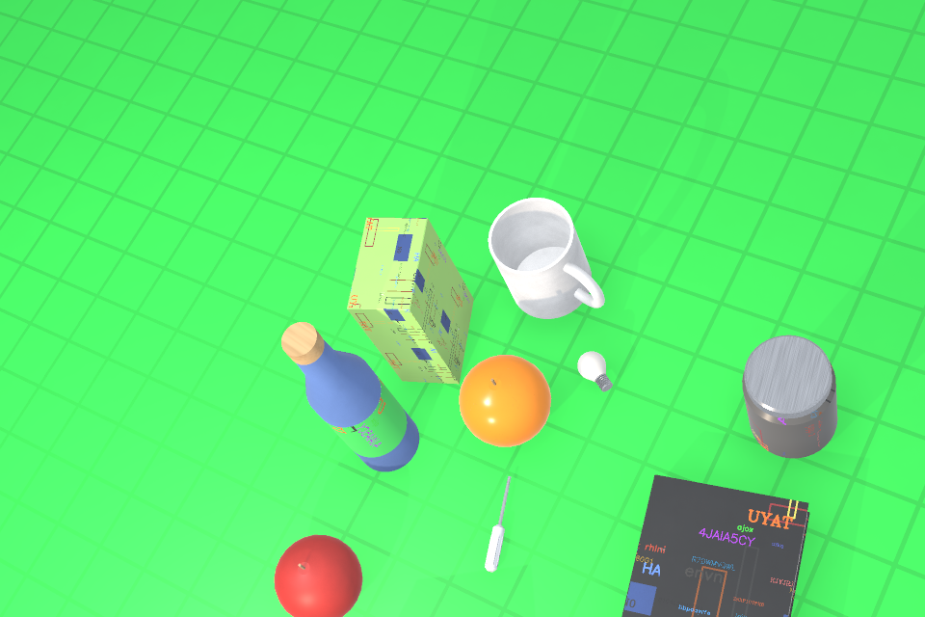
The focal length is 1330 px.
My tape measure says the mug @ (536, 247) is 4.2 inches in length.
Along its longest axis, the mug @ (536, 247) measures 4.2 inches.
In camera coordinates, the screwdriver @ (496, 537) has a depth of 41.6 inches.
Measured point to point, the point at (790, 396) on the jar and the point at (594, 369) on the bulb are 7.2 inches apart.
